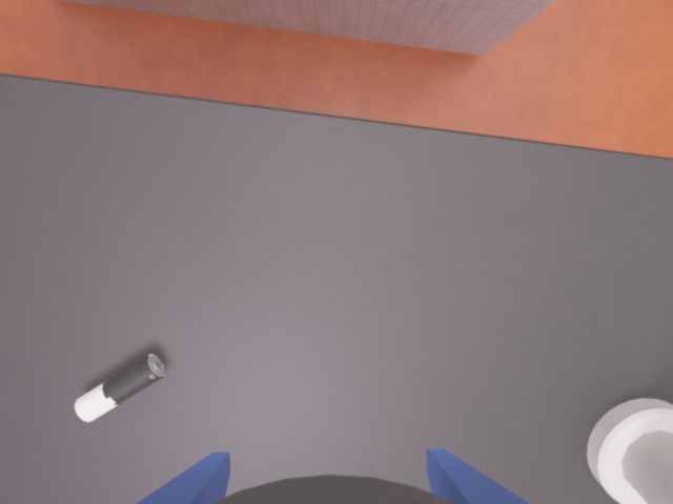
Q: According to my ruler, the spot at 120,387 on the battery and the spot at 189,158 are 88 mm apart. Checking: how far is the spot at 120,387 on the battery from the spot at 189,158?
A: 88 mm
